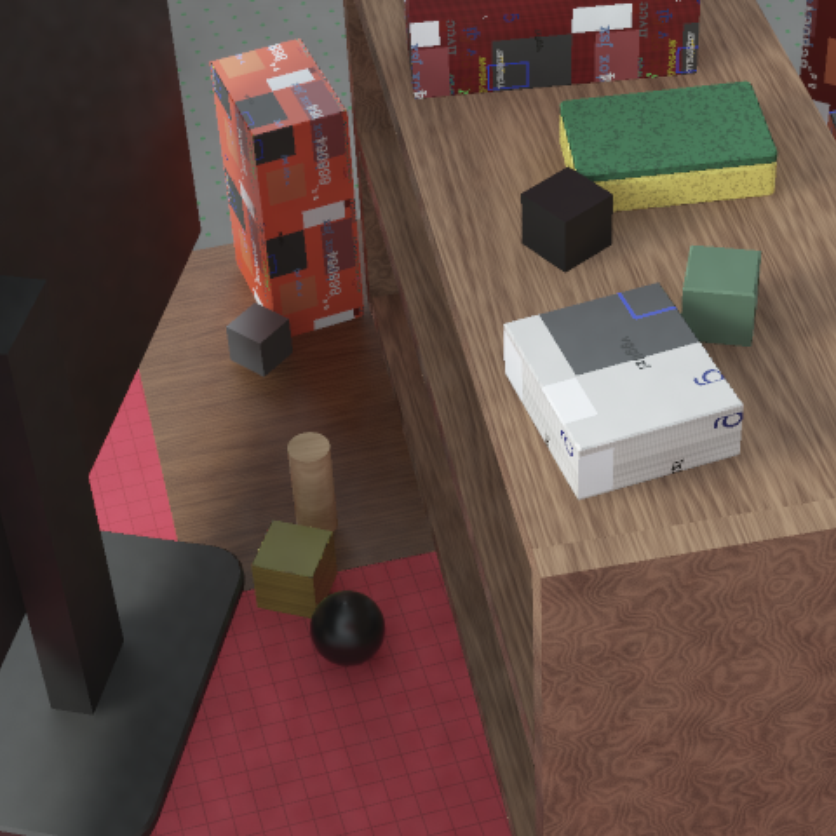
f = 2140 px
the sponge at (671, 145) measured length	10 cm
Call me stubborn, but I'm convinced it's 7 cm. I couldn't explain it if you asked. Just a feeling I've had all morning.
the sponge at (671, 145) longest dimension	10 cm
